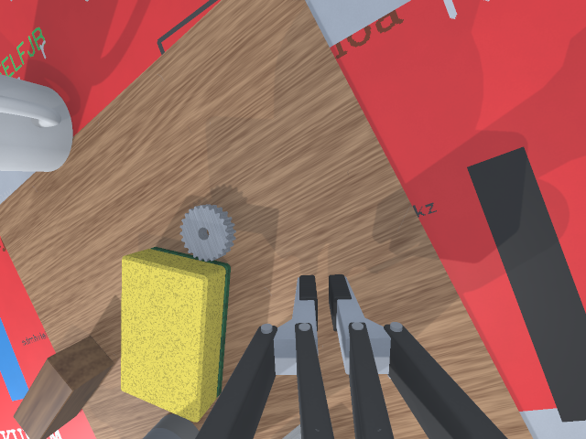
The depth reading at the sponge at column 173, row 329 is 19.7 cm.
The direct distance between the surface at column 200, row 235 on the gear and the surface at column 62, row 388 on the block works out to 17.7 cm.
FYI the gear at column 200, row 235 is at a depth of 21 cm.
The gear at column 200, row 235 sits 21 cm from the camera.
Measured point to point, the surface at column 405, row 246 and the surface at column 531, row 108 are 9.5 cm apart.
